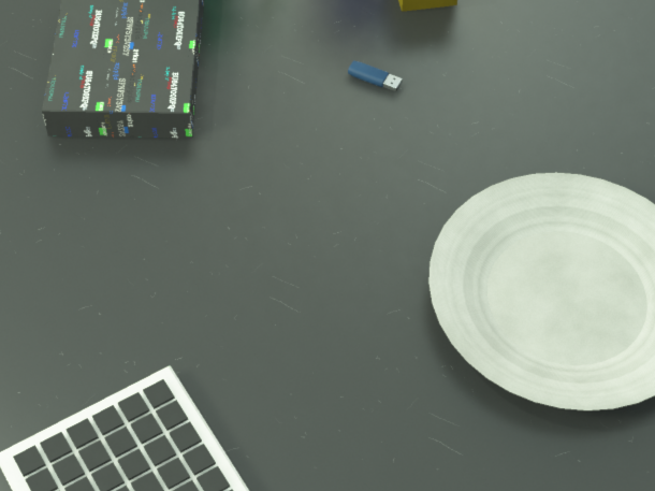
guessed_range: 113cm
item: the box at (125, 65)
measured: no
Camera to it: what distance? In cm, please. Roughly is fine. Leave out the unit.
101
